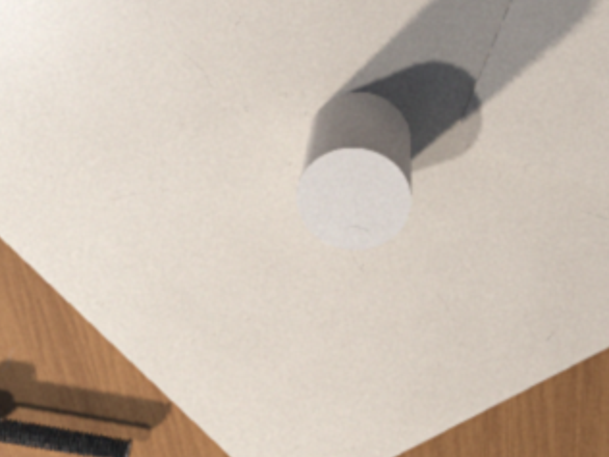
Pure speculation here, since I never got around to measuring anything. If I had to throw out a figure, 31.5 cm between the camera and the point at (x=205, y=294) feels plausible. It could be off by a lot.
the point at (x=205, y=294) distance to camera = 35.2 cm.
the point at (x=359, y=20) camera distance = 29.8 cm.
